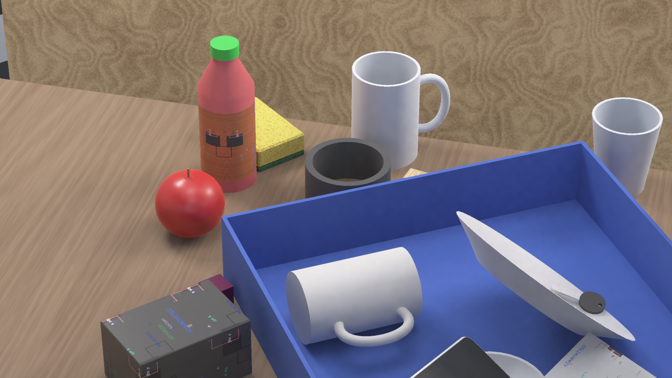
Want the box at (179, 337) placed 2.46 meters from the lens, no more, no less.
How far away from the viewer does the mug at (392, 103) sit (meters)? 1.99 meters
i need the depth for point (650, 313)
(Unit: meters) 1.83 meters
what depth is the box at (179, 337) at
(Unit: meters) 1.7 meters
